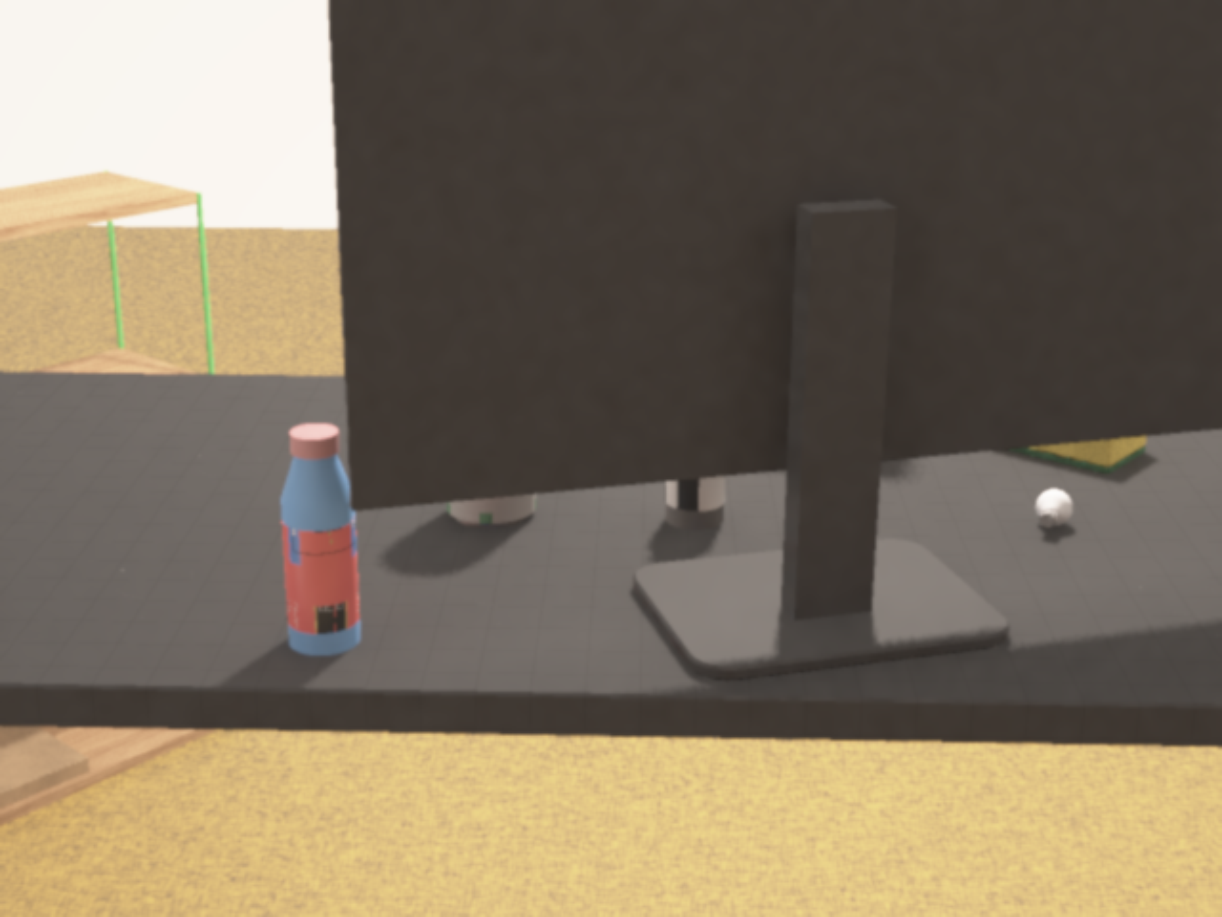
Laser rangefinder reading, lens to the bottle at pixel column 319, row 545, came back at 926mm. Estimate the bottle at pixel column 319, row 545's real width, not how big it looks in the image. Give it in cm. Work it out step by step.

Depth ≈ 92.6 cm (as stated)
Endpoints: (283, 541), (353, 537)
Span in pixels = √((353 − 283)² + (541 − 537)²) = 70 px
Focal length ≈ 1830 px
Physical span = depth × span in pixels / focal length = 92.6 × 70 / 1830 = 3.5 cm
